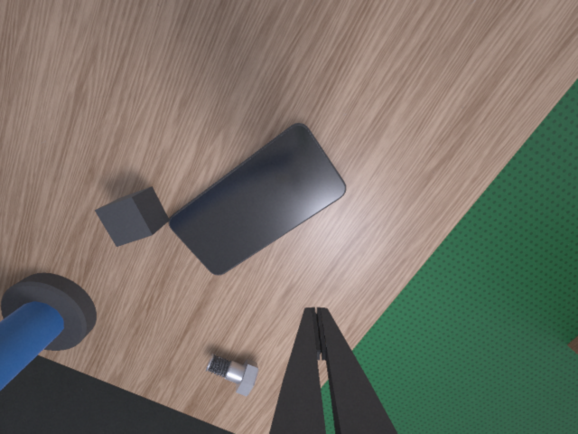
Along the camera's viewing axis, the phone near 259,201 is 267 millimeters out.
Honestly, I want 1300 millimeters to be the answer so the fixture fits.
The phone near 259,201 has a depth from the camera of 267 millimeters.
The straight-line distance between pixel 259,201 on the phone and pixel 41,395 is 550 millimeters.
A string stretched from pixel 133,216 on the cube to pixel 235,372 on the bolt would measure 202 millimeters.
